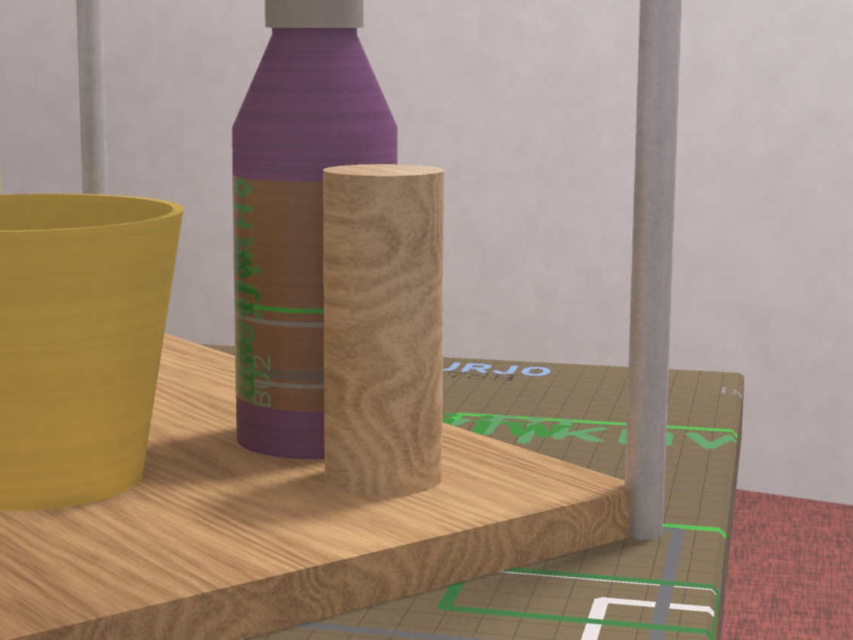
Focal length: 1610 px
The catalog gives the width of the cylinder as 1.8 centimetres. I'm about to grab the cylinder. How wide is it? 1.8 centimetres
